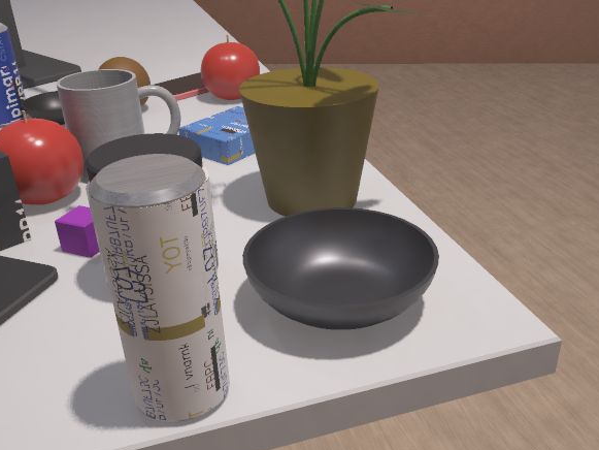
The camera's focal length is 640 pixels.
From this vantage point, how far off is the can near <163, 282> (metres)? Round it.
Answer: The depth of the can near <163, 282> is 0.29 meters.
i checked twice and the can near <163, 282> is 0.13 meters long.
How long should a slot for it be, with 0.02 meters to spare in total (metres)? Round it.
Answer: That comes to 0.15 meters.
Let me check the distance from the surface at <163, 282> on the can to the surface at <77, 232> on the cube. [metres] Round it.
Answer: Between the surface at <163, 282> on the can and the surface at <77, 232> on the cube, the distance is 0.21 meters.
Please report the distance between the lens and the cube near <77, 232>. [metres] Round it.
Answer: The range from the camera to the cube near <77, 232> is 0.46 meters.
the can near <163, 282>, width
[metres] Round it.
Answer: In reality, the can near <163, 282> is 0.05 meters wide.
